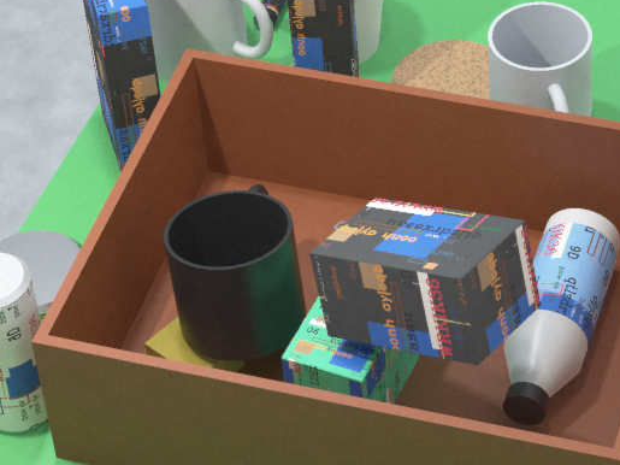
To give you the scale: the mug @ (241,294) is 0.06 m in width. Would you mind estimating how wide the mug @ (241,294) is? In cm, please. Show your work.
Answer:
Physical size = 6.0 cm (from the question)
No estimate is needed, so the answer is 6.0 cm.
